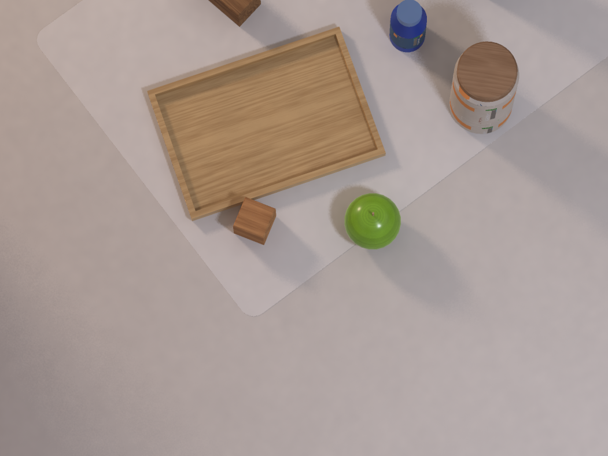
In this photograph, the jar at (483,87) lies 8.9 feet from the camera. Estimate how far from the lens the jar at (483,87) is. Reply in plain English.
8.9 feet.
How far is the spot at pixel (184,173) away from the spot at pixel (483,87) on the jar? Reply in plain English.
Straight line: 1.1 feet.
